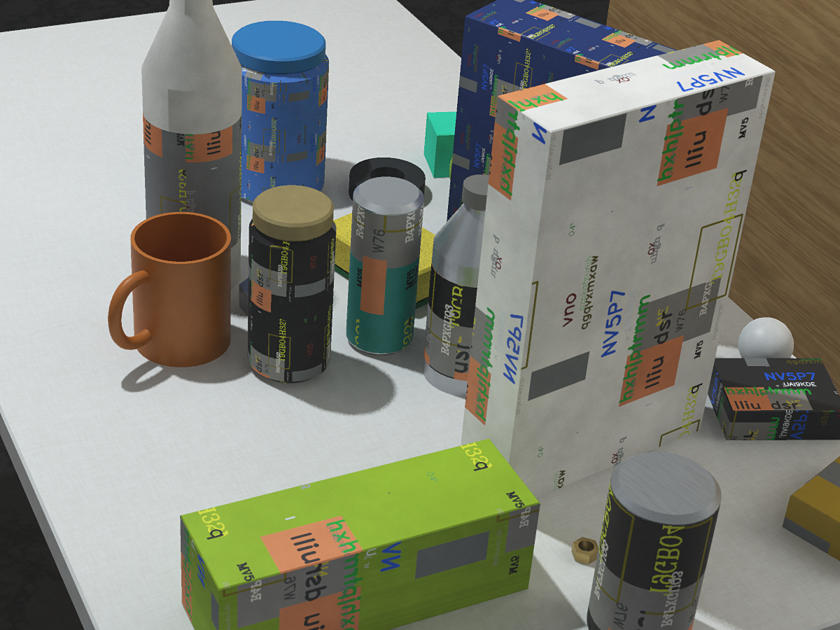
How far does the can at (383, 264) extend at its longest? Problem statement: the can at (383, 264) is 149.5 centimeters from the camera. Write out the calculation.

Depth = 149.5 cm (given)
Endpoints: (379, 355), (389, 177)
Span in pixels = √((389 − 379)² + (355 − 177)²) = 178 px
Focal length ≈ 1600 px
Actual span = depth × span in pixels / focal length = 149.5 × 178 / 1600 = 16.6 cm
